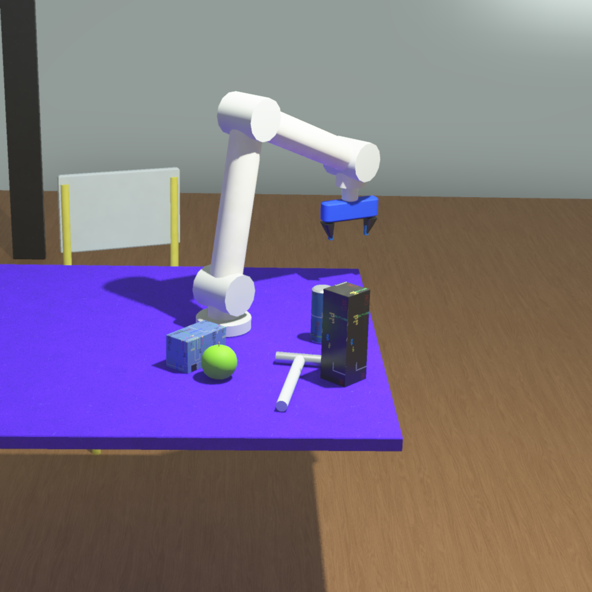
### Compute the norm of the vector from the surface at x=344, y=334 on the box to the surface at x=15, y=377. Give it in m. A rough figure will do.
0.7 m or so.

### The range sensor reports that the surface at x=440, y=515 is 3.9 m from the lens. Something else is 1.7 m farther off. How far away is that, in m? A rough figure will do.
That comes to 5.6 m.

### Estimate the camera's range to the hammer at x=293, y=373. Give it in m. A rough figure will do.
2.8 m.

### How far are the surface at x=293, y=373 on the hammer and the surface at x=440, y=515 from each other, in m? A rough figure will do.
1.3 m

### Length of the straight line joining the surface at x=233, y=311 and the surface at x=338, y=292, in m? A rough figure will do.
It comes to 0.4 m.

